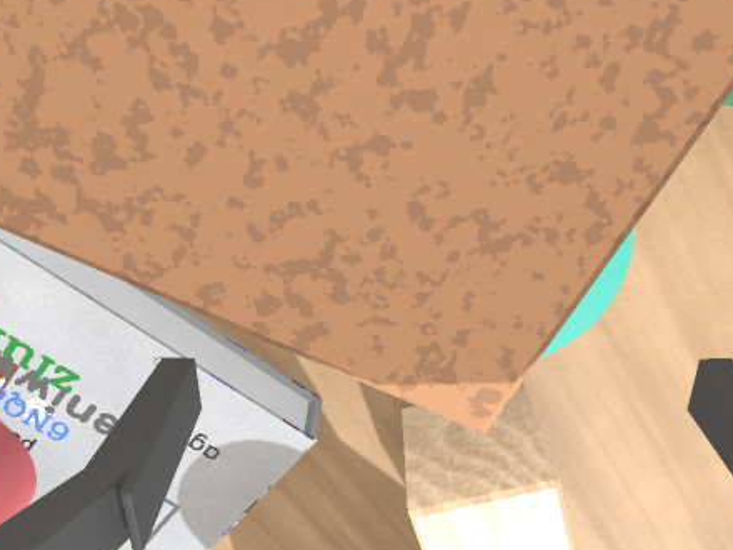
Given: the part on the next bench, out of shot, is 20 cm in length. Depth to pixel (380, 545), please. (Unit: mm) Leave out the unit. 174
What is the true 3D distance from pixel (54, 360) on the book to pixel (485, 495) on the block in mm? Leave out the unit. 90
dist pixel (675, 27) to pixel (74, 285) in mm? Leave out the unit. 121
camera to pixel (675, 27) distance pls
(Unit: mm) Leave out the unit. 28
